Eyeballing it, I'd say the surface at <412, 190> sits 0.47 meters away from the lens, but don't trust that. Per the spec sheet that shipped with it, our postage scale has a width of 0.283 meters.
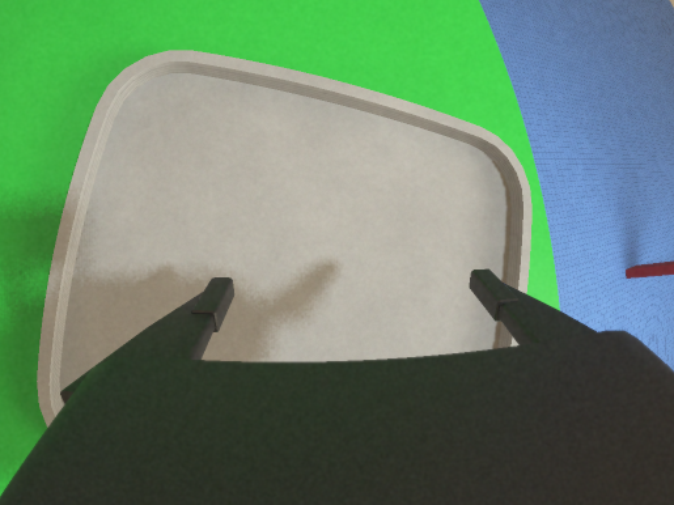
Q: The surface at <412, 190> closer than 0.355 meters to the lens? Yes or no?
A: Yes.
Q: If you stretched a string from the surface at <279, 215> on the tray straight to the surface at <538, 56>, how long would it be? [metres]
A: Roughly 1.775 meters in a straight line.
